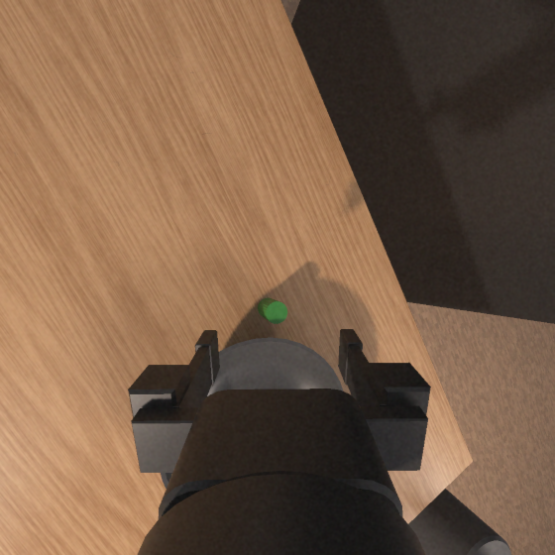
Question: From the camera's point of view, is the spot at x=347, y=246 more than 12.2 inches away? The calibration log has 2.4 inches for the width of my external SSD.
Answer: No

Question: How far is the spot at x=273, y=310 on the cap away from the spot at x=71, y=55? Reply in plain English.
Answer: The distance from the spot at x=273, y=310 on the cap to the spot at x=71, y=55 is 9.3 inches.

